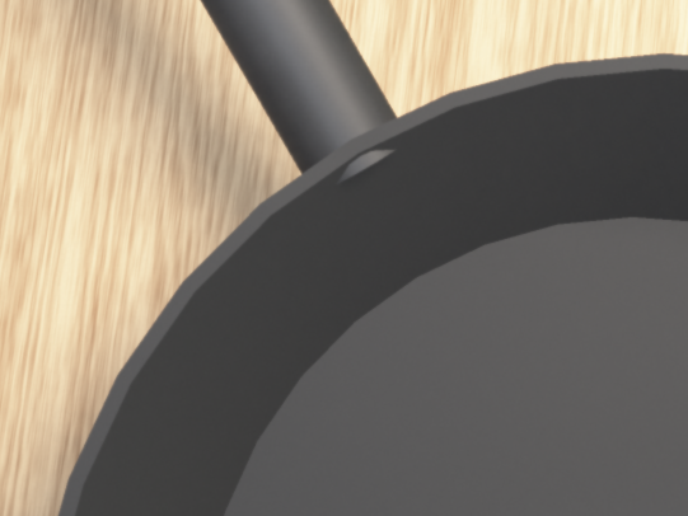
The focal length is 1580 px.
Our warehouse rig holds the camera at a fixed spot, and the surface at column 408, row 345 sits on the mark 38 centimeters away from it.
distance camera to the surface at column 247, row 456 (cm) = 37.7
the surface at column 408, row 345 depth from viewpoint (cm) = 38
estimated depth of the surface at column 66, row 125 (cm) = 39
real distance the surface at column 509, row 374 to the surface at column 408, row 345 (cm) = 2.5
